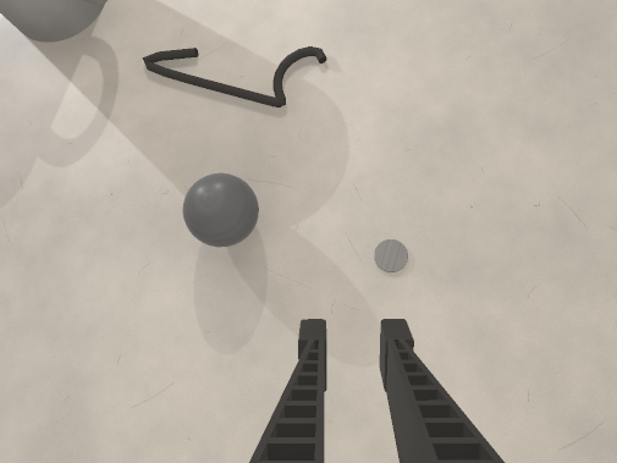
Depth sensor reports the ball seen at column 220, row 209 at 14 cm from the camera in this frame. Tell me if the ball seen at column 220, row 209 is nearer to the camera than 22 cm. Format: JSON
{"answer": true}

